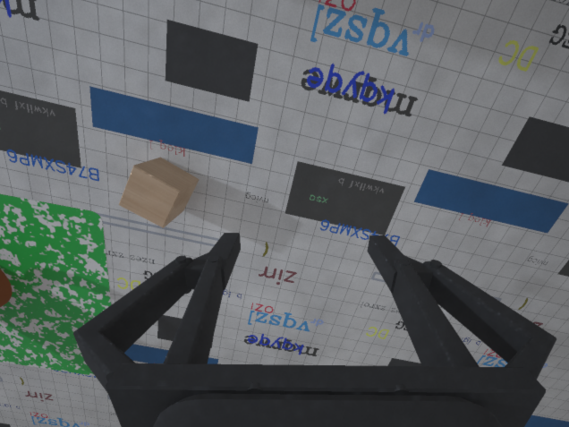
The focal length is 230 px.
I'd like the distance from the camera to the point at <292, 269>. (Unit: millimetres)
About 205 mm.

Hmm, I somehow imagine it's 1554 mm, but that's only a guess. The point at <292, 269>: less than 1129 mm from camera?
Yes.

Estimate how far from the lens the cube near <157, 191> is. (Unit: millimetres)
149 mm, roughly.

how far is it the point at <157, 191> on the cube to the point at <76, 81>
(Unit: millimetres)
Close to 94 mm.

